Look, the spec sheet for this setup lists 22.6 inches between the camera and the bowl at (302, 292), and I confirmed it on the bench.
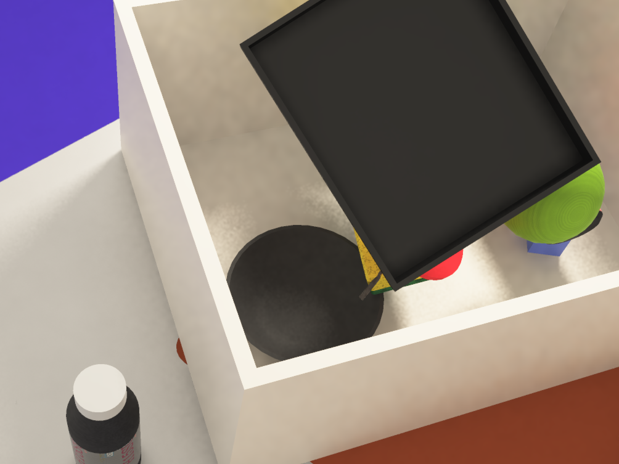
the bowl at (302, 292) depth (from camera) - 22.6 inches.
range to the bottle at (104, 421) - 17.1 inches.
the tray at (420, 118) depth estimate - 18.9 inches.
